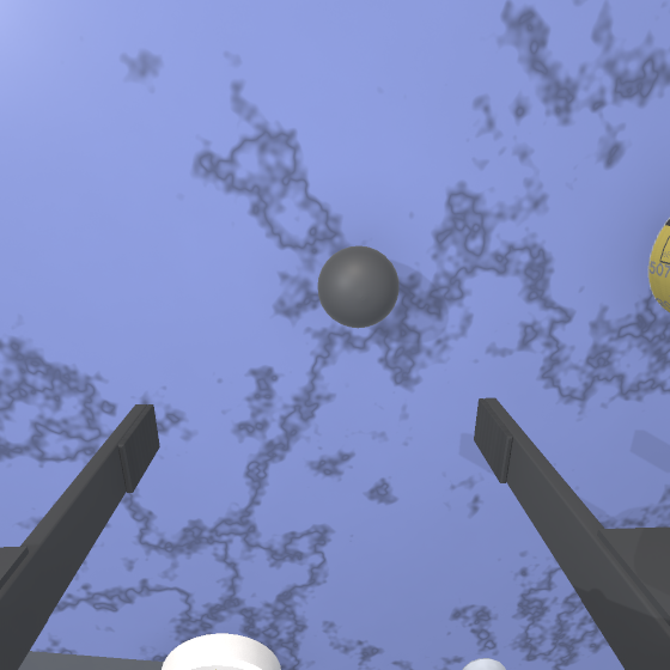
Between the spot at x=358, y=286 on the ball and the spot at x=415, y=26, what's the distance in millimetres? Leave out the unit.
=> 119
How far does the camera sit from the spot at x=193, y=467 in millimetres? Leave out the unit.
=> 268
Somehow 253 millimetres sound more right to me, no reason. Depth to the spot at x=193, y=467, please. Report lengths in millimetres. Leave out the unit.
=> 268
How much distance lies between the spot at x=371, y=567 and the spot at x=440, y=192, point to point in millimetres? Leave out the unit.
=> 251
